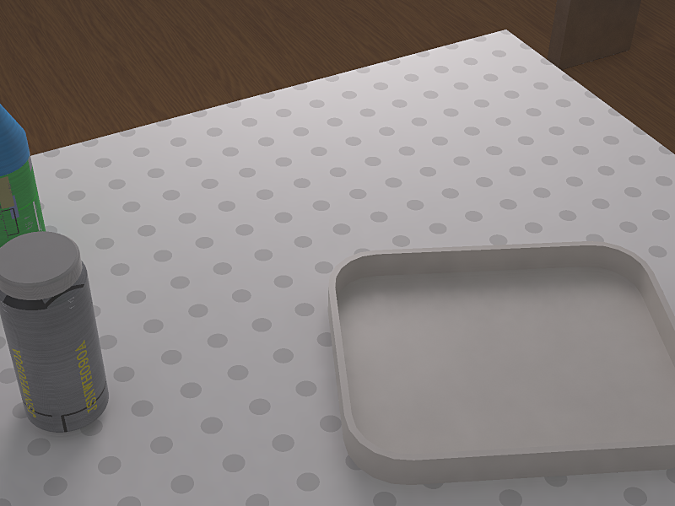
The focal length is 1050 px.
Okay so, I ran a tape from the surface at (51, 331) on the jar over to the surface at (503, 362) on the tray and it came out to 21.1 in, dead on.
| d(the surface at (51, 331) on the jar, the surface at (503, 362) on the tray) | 21.1 in |
